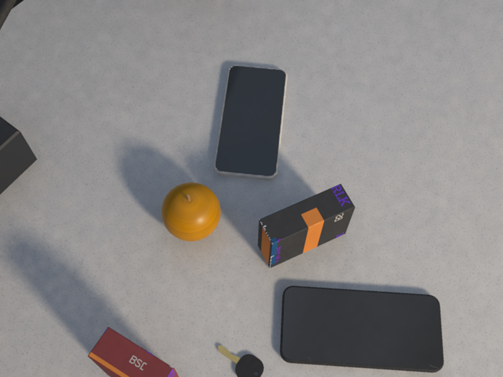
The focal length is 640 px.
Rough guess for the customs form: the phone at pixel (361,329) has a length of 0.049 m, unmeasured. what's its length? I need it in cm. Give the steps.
Distance ≈ 61.2 cm
Edge pixels: (281, 323), (441, 334)
Apparent size = √((441 − 281)² + (334 − 323)²) = 160 px
Real size = distance × apparent size ÷ focal length = 61.2 × 160 ÷ 640 = 15.3 cm
